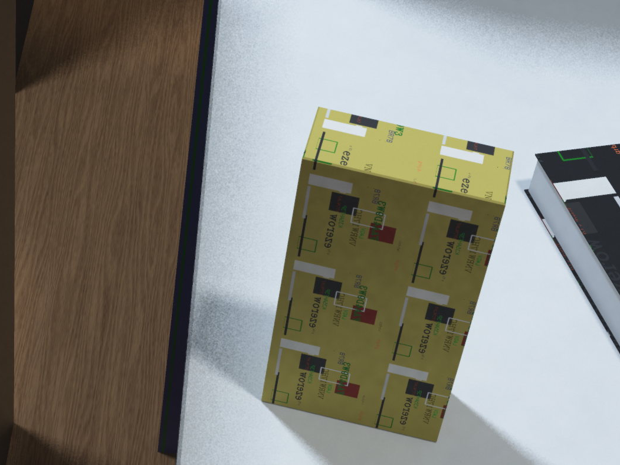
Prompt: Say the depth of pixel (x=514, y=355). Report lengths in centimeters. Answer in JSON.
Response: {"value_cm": 90.1}

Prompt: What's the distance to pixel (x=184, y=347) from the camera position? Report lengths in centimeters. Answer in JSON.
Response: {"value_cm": 147.2}

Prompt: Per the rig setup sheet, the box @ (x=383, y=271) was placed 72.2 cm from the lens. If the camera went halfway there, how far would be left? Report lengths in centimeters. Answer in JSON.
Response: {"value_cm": 36.1}

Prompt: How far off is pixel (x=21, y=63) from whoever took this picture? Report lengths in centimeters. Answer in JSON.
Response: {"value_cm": 185}

